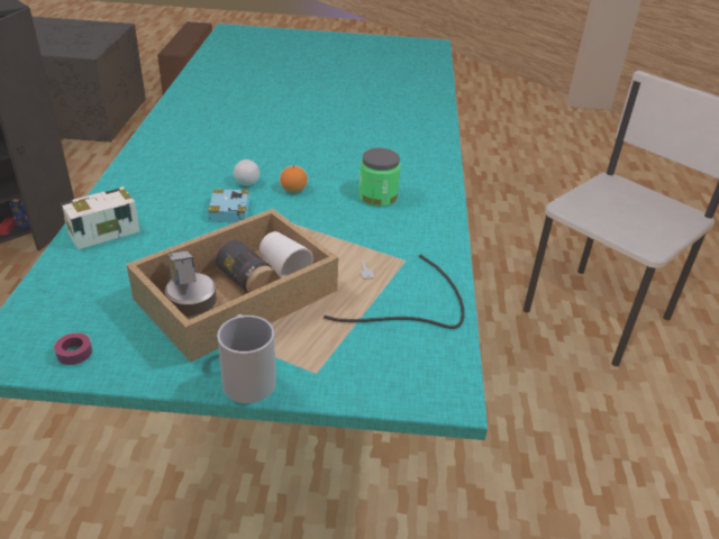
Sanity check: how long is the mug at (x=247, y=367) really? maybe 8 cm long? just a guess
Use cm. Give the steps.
Distance: about 103.4 cm
Opposite edges: (245, 315), (248, 402)
Size in the image = sqrt((248 - 245)^2 + (402 - 315)^2) = 87 px
Focal length: about 690 px
True size = distance * size in the image / focal length = 103.4 * 87 / 690 = 13.0 cm
